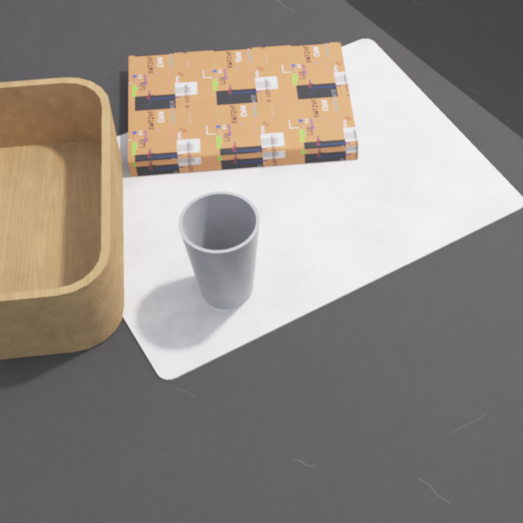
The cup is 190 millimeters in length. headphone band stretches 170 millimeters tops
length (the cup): 190 millimeters
